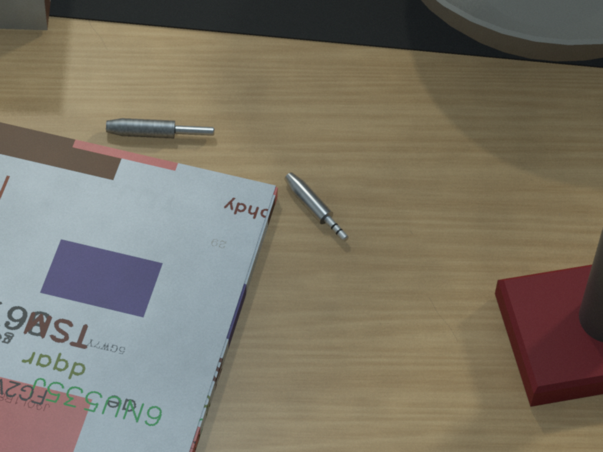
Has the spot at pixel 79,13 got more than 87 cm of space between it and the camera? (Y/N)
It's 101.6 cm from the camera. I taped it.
Y
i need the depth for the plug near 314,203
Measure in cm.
94.7 cm
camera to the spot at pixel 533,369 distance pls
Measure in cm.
89.1 cm
